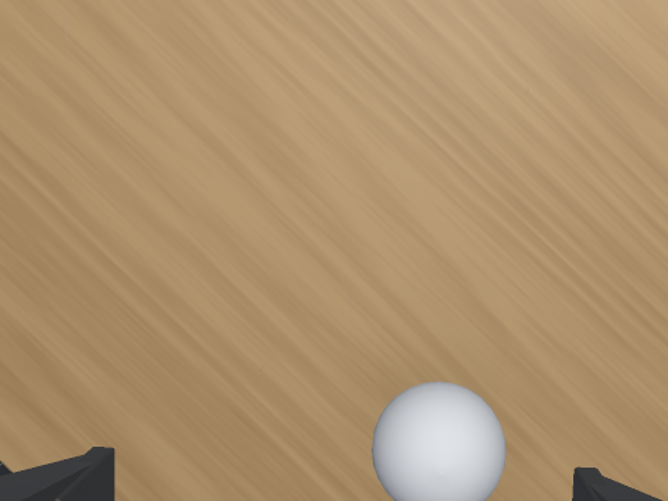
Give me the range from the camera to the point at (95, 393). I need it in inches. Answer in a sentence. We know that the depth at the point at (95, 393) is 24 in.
The answer is 24 in.
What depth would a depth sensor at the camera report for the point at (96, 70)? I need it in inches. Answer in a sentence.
The camera is 23.5 in from the point at (96, 70).
